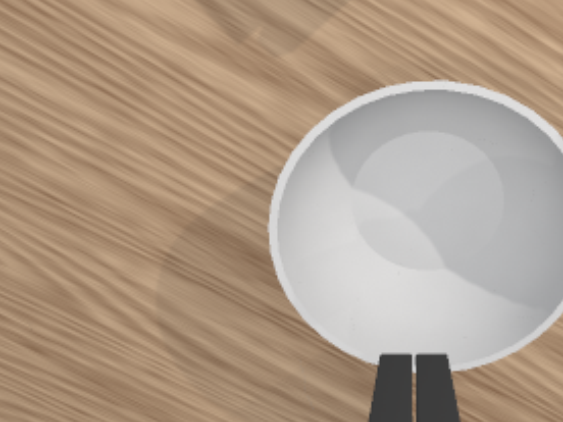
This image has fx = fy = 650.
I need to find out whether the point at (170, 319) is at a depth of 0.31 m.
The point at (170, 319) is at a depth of 0.3 m.
